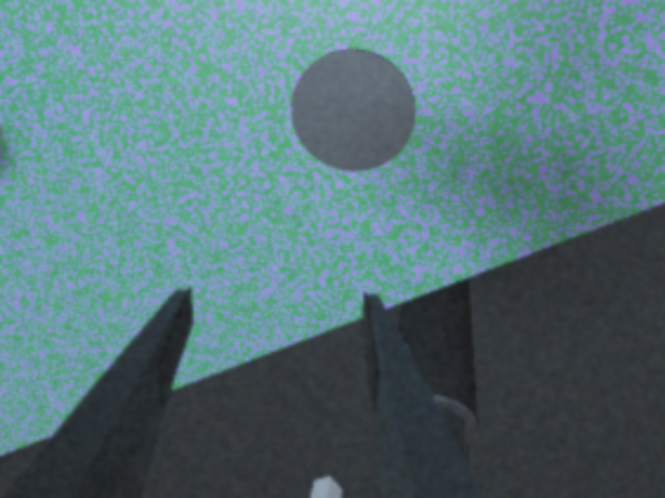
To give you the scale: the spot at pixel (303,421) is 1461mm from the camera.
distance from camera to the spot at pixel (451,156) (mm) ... 362
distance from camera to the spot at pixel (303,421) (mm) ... 1461
